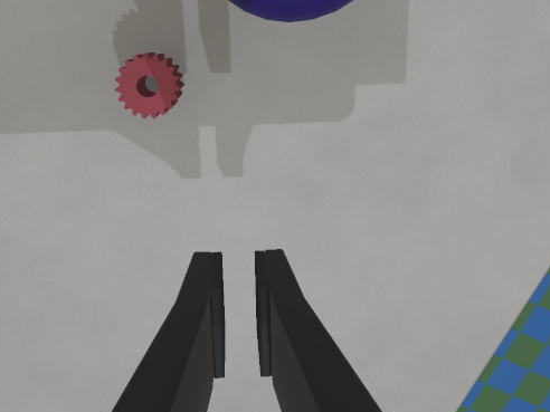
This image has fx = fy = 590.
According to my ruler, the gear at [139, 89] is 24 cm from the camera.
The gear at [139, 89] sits 24 cm from the camera.
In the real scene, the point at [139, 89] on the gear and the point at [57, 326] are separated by 12.9 cm, point to point.
